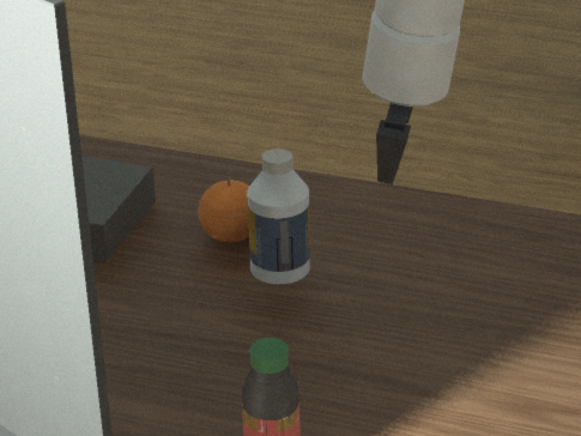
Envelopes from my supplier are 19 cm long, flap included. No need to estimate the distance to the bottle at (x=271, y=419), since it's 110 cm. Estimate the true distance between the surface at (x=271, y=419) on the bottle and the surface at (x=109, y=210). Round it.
Straight line: 42 cm.

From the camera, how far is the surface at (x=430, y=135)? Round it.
That's 319 cm.

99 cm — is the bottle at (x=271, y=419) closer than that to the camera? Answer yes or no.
No

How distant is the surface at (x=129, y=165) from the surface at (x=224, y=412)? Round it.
It comes to 39 cm.

